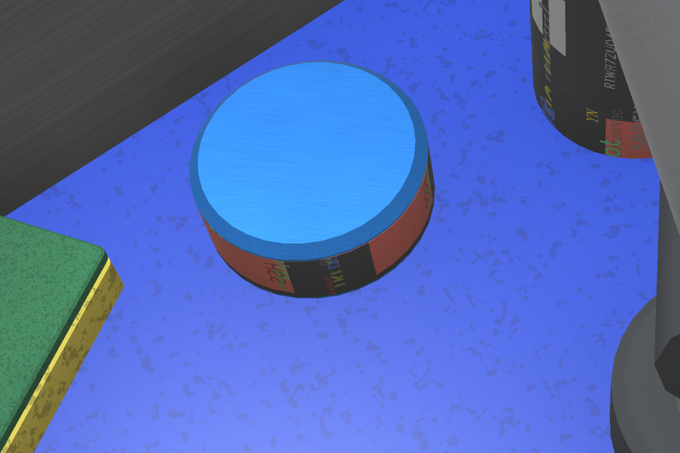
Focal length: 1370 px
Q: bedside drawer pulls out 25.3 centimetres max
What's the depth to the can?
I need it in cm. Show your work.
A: True size ≈ 8.3 cm
Edges: (194, 198), (431, 161)
Size in the image = √((431 − 194)² + (198 − 161)²) = 240 px
Distance = focal length × true size / size in the image = 1370 × 8.3 / 240 = 47.4 cm
